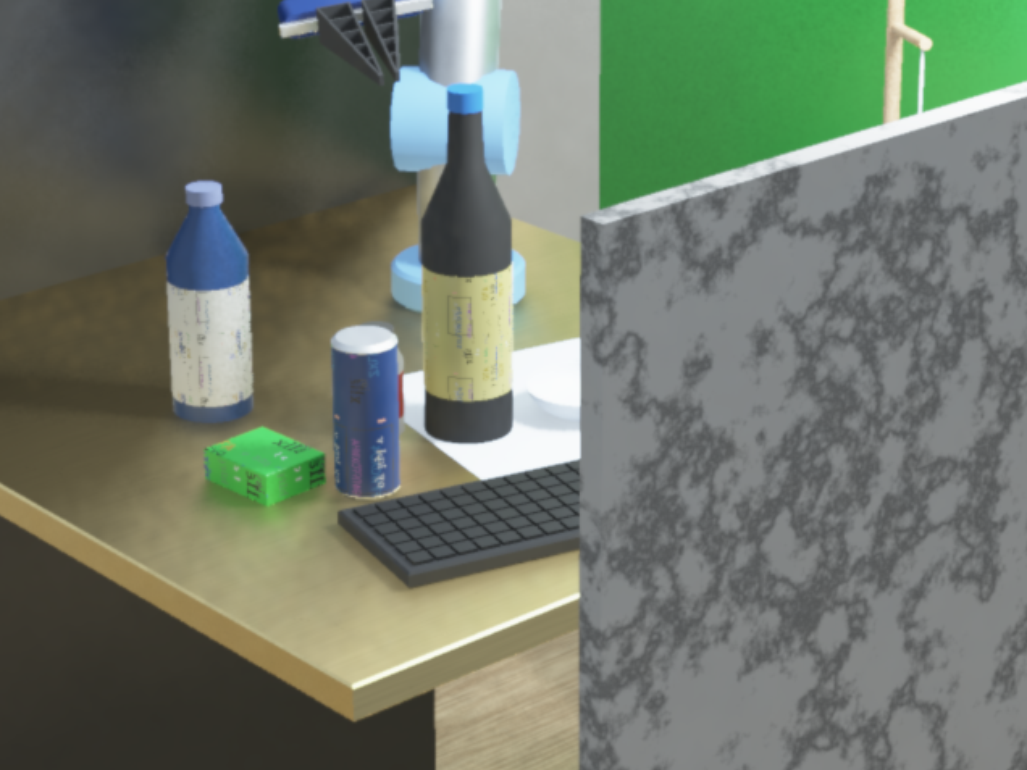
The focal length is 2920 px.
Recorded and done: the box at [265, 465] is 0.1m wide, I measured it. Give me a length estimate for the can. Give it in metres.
0.16m.
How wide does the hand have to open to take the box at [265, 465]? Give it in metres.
0.1m.
